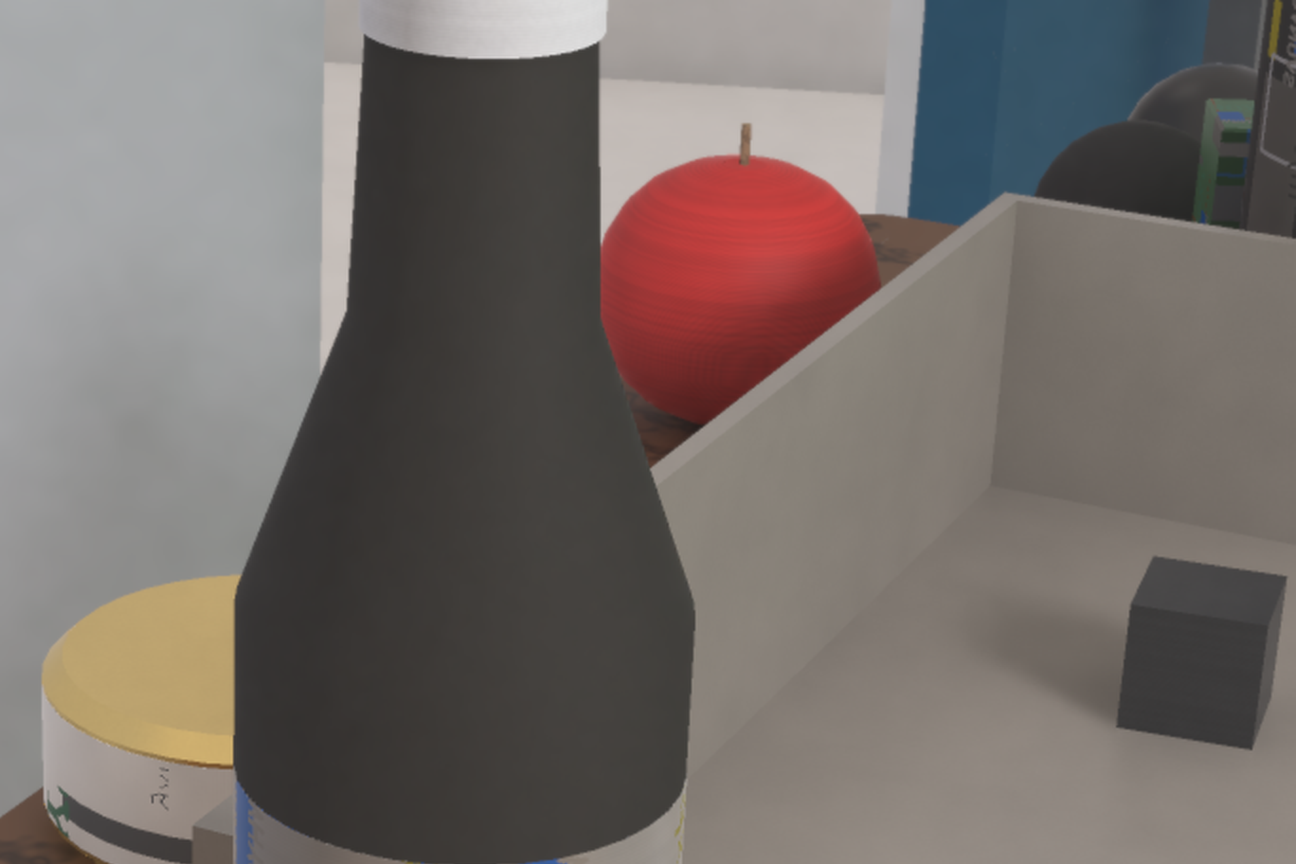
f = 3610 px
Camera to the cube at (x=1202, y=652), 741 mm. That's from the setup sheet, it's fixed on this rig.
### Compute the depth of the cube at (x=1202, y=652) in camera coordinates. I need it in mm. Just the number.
741

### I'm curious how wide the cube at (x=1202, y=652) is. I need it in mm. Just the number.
30

